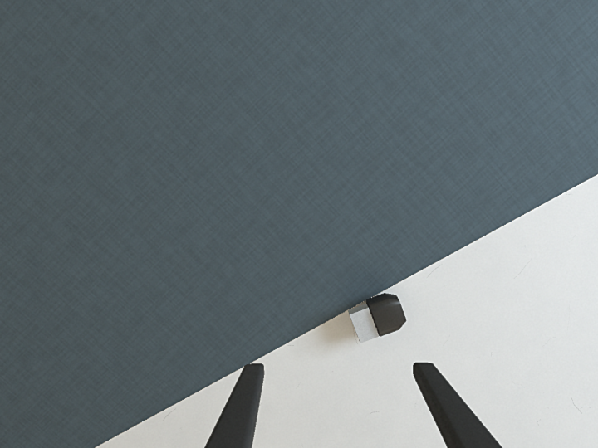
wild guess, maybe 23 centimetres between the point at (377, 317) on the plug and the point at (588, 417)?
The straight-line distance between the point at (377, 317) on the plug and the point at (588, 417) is 16 centimetres.
